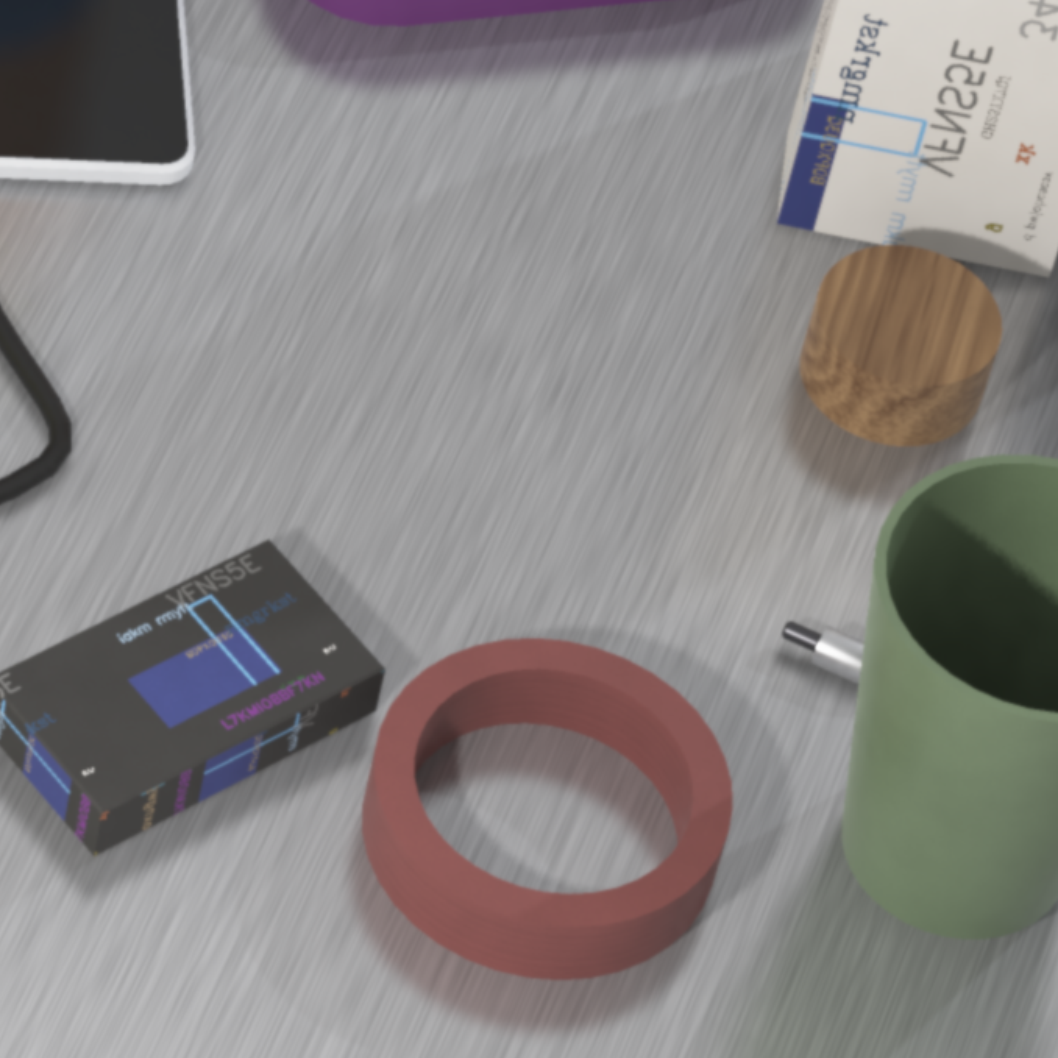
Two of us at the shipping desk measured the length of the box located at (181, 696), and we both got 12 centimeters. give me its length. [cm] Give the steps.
True size = 12.0 cm (as stated)
There's nothing to calculate: the length is 12.0 cm.
